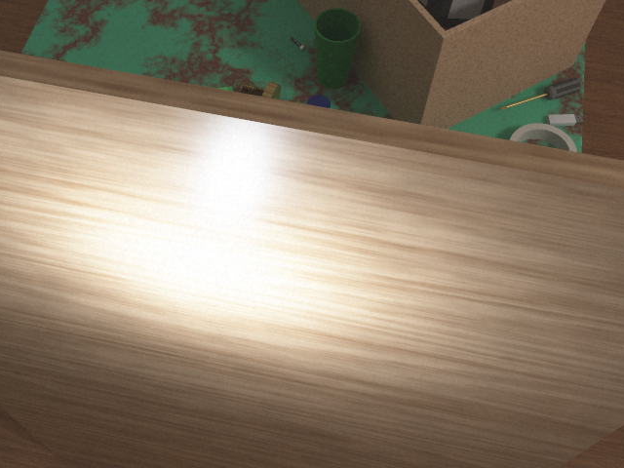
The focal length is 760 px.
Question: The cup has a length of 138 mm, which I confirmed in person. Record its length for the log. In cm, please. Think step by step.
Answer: Real span = 13.8 cm (from the question)
Answer: 13.8 cm
